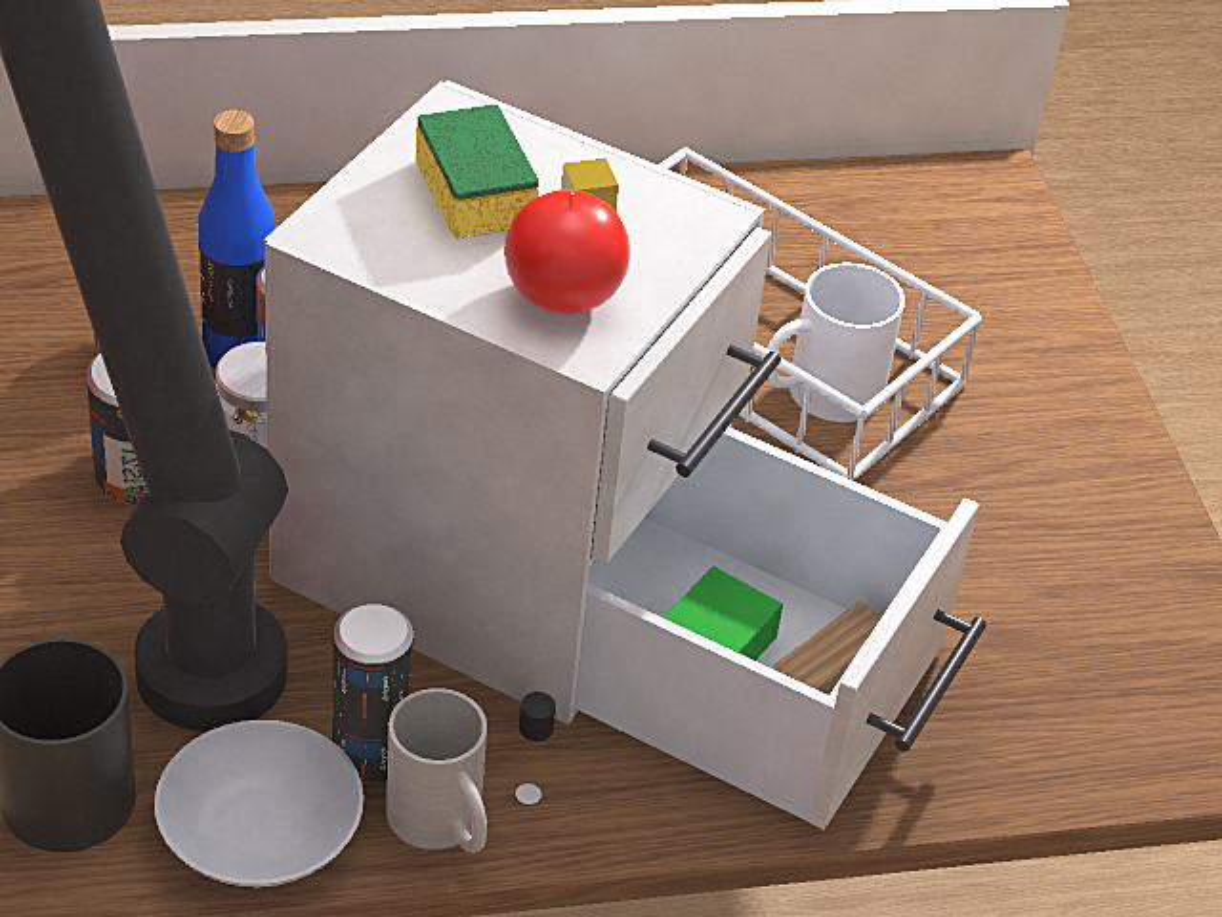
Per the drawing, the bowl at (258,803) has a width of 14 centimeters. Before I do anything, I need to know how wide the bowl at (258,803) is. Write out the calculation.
Actual size ~ 14.0 cm, as given
Answer: 14.0 cm
